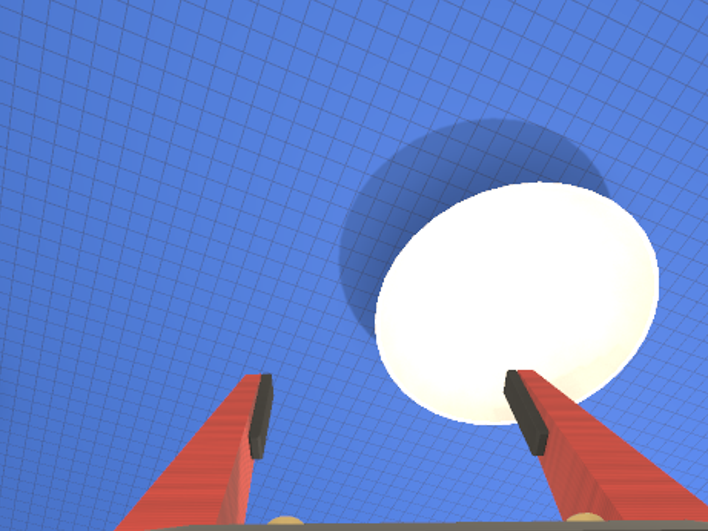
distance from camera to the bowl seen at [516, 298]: 34.5 centimetres
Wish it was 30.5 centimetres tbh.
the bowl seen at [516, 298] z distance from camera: 34.5 centimetres
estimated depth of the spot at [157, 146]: 28.8 centimetres
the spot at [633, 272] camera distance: 31.4 centimetres
